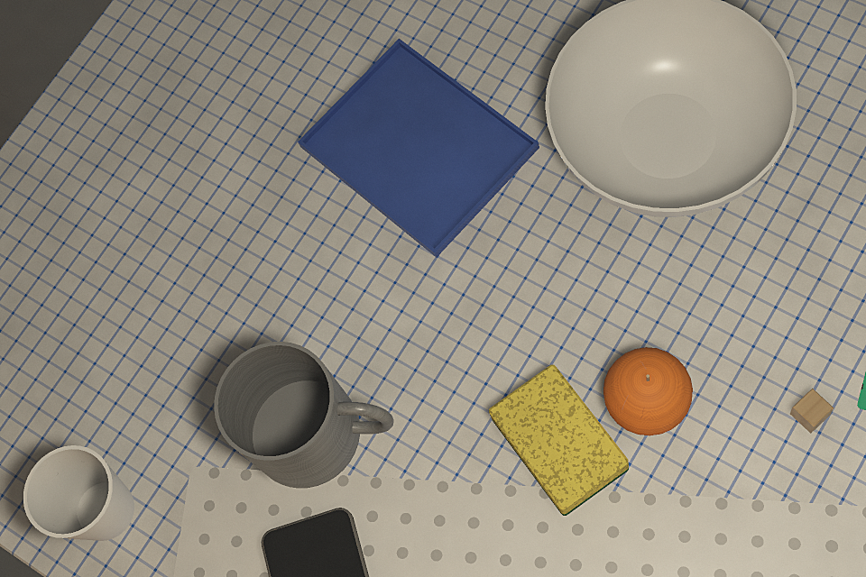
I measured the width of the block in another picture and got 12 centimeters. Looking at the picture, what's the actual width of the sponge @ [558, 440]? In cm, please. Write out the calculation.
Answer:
Depth ≈ 101.5 cm
Edge pixels: (525, 464), (593, 414)
Span in the image = √((593 - 525)² + (464 - 414)²) = 84 px
Focal length ≈ 1320 px
Physical span = depth × span in the image / focal length = 101.5 × 84 / 1320 = 6.5 cm
